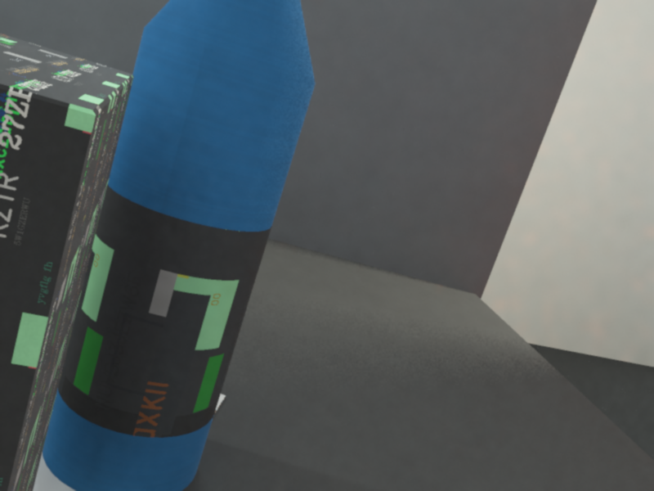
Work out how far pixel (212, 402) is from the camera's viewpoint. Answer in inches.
Looks like 14 inches.
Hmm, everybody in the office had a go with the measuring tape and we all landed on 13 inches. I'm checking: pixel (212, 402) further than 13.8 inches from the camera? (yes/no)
No
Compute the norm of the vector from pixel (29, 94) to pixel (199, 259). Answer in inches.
It comes to 6.7 inches.
